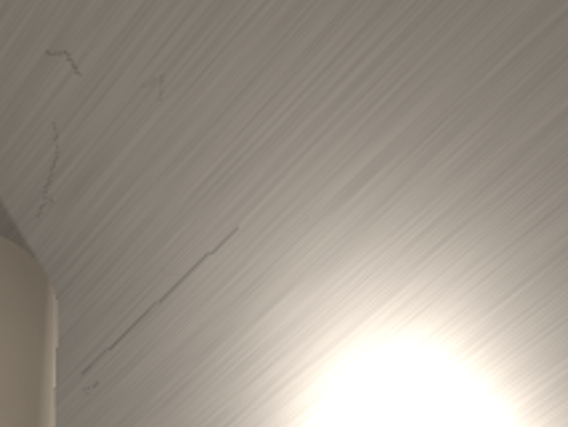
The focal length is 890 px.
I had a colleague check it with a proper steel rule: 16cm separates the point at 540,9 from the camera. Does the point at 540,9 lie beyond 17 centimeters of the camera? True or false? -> False
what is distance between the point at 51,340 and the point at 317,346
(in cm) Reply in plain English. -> Straight line: 6 centimeters.
